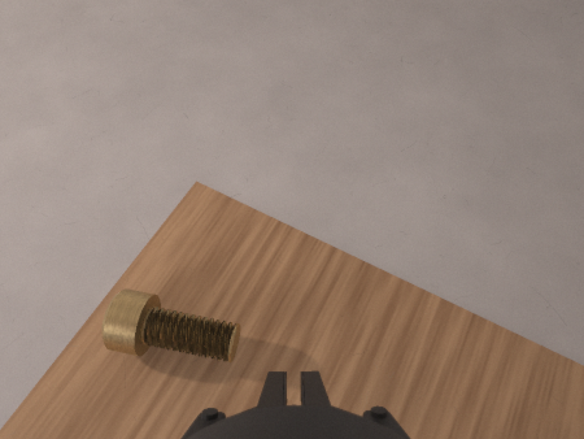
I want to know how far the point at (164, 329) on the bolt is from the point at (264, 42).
Roughly 9.6 inches.

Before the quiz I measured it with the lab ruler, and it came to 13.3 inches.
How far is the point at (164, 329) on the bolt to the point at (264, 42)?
13.3 inches.

